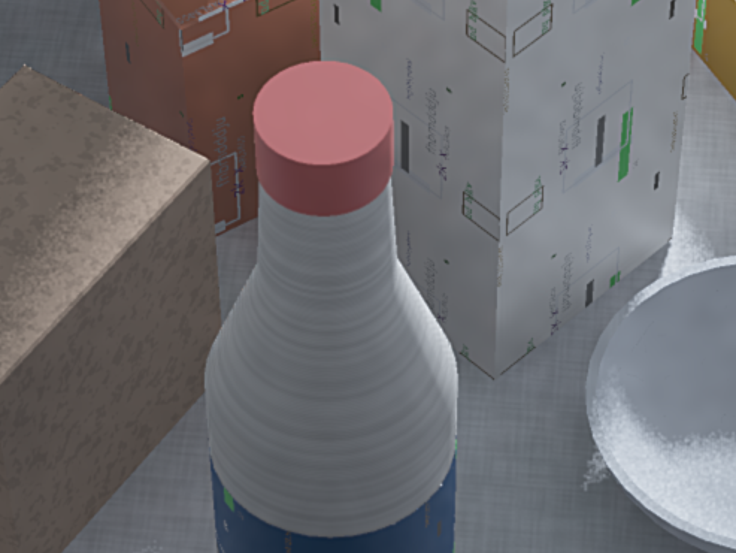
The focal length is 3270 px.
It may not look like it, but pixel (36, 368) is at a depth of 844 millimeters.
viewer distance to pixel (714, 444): 926 millimeters
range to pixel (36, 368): 844 millimeters
